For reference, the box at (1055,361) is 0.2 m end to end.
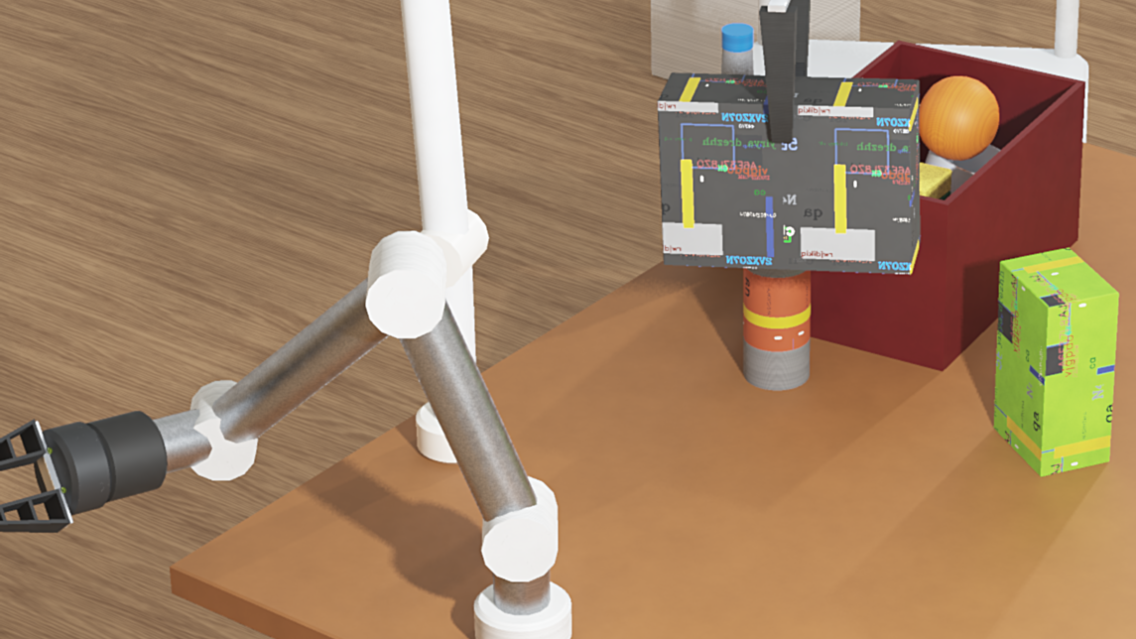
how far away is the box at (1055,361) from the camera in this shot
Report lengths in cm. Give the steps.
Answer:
True size ≈ 20.0 cm (given)
Edges: (1051, 474), (1060, 250)
Apparent size = √((1060 − 1051)² + (474 − 250)²) = 224 px
Focal length ≈ 3640 px
Distance = focal length × true size ÷ apparent size = 3640 × 20.0 ÷ 224 = 325.0 cm
